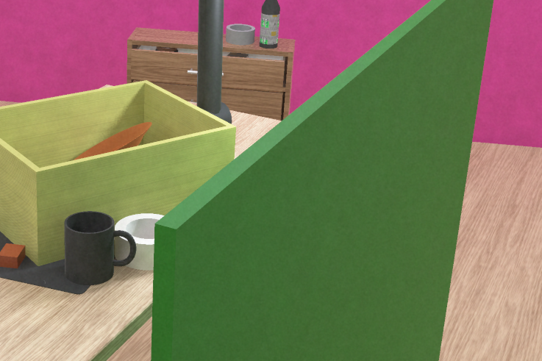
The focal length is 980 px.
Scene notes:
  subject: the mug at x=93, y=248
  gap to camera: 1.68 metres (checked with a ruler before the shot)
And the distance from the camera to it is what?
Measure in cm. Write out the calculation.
Depth ≈ 168.0 cm (given)
Answer: 168.0 cm
